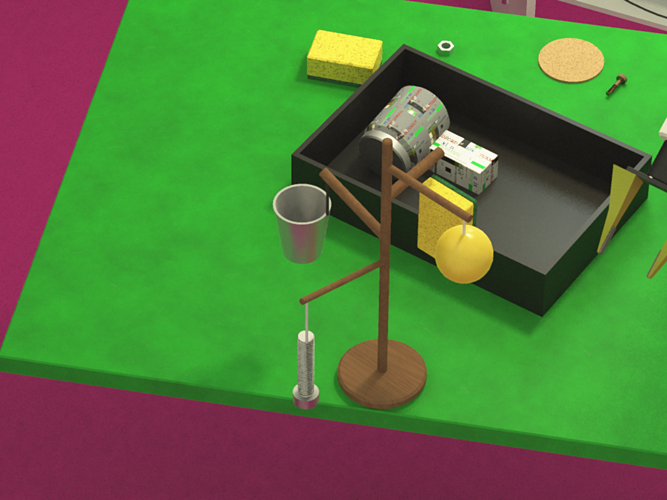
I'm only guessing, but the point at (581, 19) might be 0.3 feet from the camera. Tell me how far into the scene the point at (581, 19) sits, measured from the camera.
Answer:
roughly 18 feet
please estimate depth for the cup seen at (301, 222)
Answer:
roughly 12.6 feet
